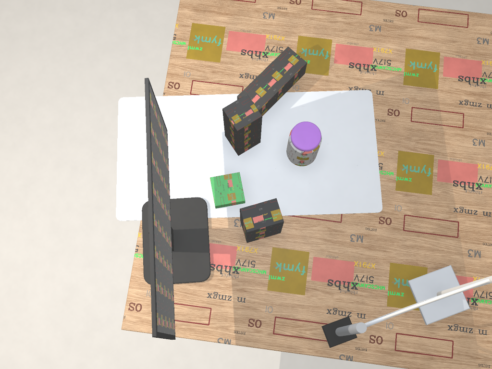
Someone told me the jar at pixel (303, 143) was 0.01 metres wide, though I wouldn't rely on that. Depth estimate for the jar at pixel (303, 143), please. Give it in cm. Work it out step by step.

Real size ≈ 7.8 cm
Opposite edges: (288, 140), (319, 147)
Apparent size = sqrt((319 - 288)^2 + (147 - 140)^2) = 32 px
Focal length ≈ 630 px
Distance = focal length * real size / apparent size = 630 * 7.8 / 32 = 153.6 cm
